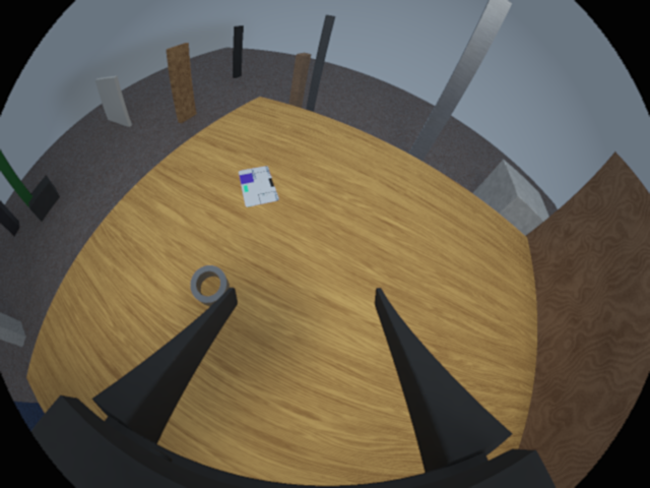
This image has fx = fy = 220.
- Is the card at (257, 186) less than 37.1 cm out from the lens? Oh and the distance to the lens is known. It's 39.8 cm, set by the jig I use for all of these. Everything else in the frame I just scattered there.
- No.
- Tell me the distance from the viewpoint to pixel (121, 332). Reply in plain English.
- The range from the camera to pixel (121, 332) is 21.2 cm.
